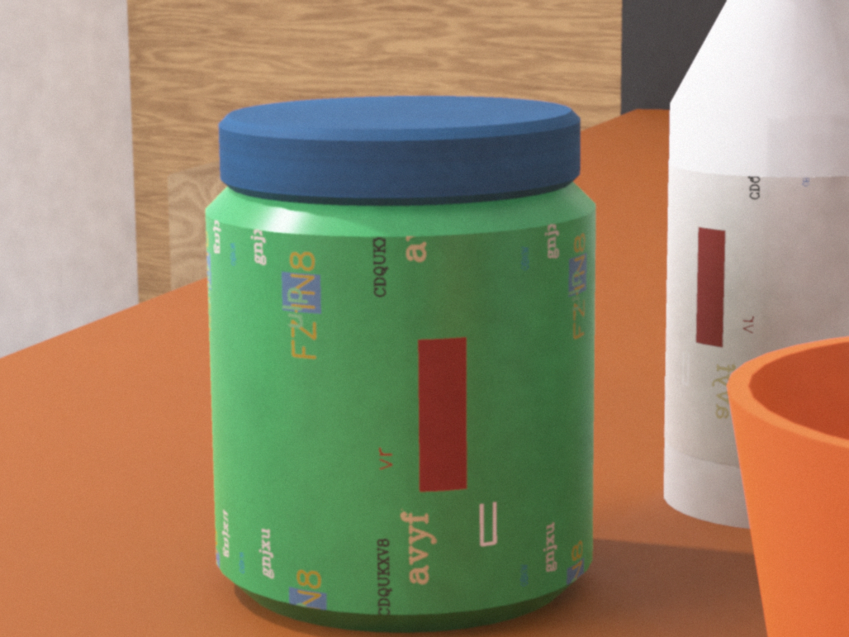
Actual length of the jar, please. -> 4.6 in
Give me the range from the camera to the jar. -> 15.6 in
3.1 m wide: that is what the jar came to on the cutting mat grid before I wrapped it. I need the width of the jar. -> 3.1 m can't be right. It looks like about 3.1 in.
